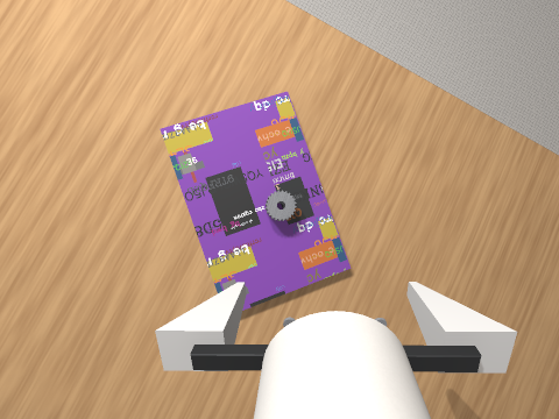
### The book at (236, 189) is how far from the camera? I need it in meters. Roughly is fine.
0.28 m

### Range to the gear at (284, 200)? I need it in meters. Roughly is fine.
0.27 m

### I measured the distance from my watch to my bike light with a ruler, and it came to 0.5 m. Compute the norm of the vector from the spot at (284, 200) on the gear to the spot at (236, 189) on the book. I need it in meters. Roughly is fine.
0.05 m

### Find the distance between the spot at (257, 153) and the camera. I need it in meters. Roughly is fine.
0.29 m

